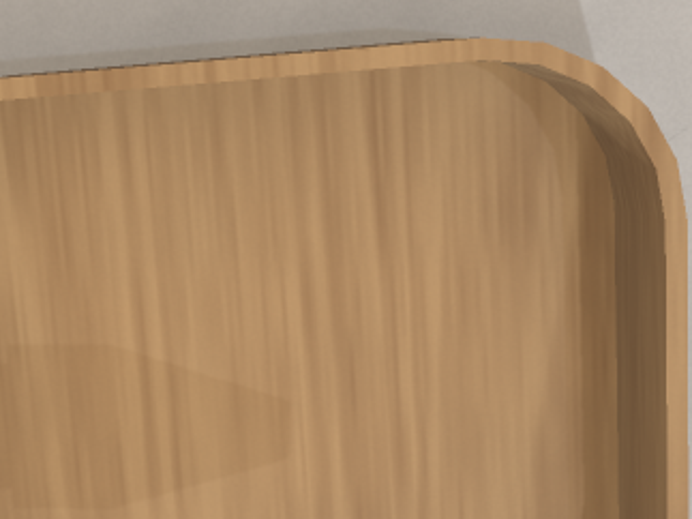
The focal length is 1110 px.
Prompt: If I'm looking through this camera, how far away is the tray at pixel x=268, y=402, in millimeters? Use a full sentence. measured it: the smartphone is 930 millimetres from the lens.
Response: Along the camera's viewing axis, the tray at pixel x=268, y=402 is 213 millimetres out.

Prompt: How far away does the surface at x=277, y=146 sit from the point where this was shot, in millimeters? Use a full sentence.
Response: The distance from the camera to the surface at x=277, y=146 is 204 millimetres.

